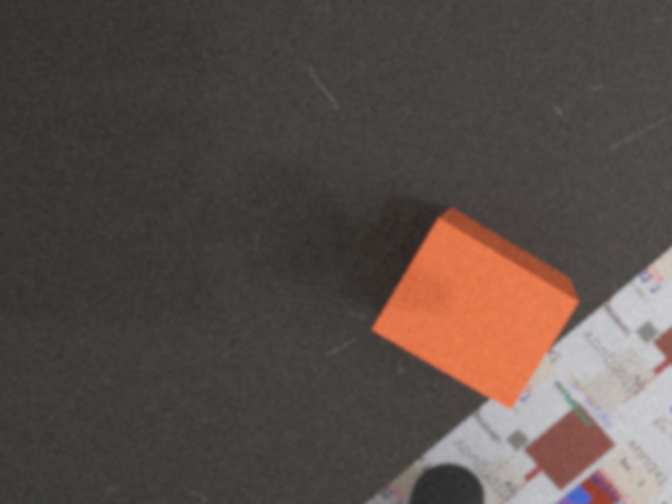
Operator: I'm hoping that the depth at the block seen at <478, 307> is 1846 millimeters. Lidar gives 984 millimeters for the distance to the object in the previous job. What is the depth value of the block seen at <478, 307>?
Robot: 207 millimeters
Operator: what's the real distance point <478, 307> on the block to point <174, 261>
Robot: 104 millimeters
